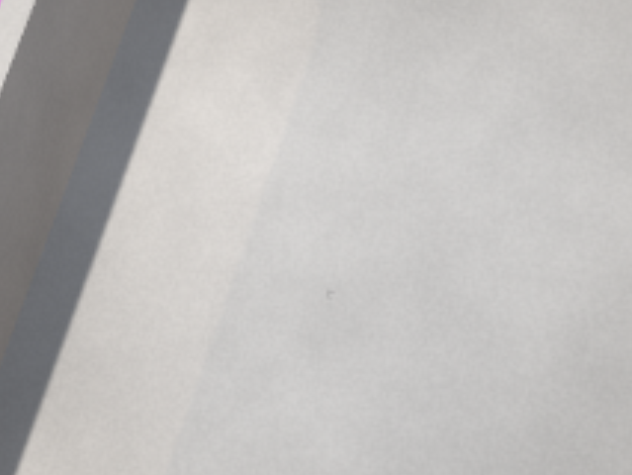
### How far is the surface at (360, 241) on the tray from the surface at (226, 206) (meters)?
0.024

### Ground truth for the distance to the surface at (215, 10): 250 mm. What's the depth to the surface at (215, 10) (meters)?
0.25

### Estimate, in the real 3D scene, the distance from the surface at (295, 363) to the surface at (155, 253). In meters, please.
0.032

